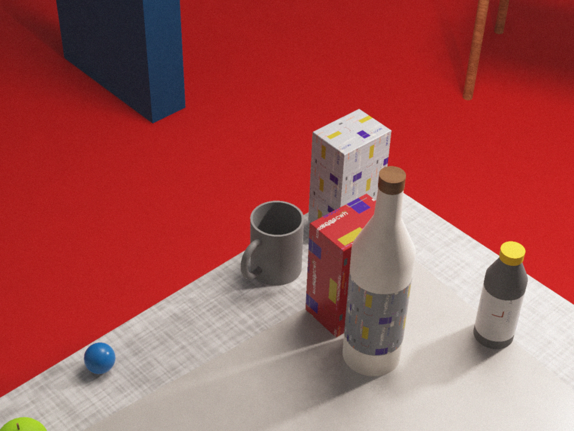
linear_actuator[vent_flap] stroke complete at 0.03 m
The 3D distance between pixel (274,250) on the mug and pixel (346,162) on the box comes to 0.16 m.
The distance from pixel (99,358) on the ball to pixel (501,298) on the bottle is 0.51 m.
